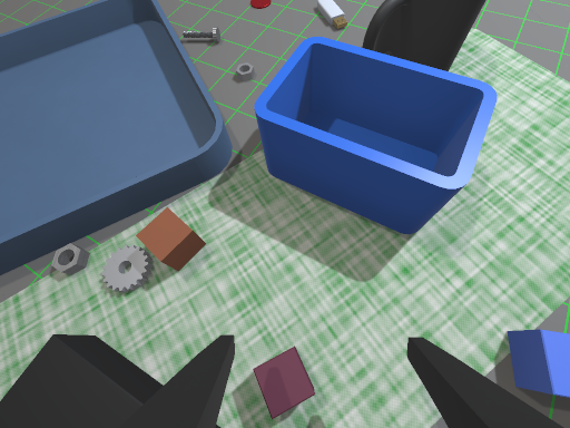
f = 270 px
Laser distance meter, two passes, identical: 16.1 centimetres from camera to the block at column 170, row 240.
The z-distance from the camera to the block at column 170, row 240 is 16.1 centimetres.
